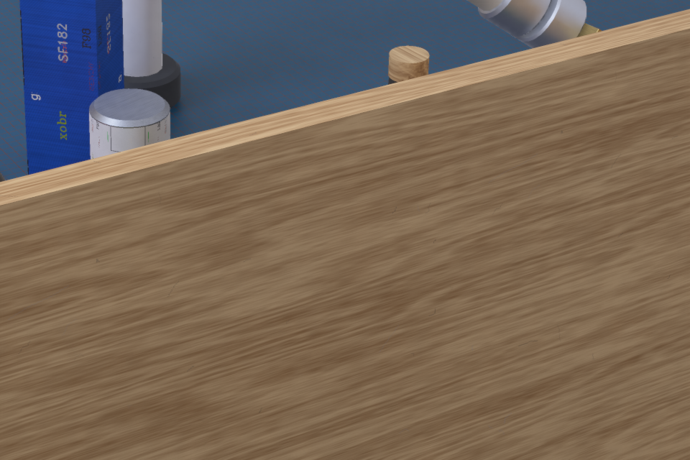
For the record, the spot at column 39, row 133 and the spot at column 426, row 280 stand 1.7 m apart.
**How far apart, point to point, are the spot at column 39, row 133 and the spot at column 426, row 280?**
1.7 m

